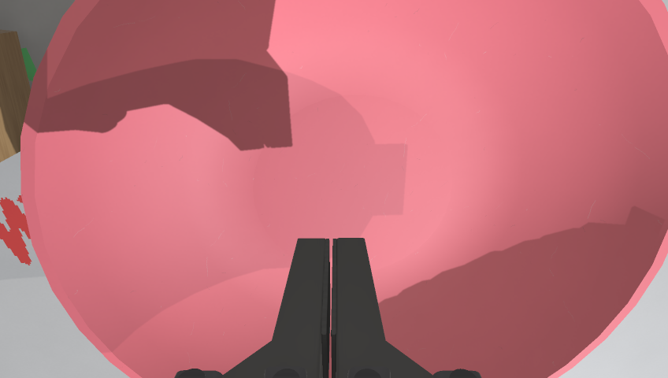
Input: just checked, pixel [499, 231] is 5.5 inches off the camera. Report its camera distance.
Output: 5.5 inches
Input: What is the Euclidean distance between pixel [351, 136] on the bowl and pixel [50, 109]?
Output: approximately 3.1 inches
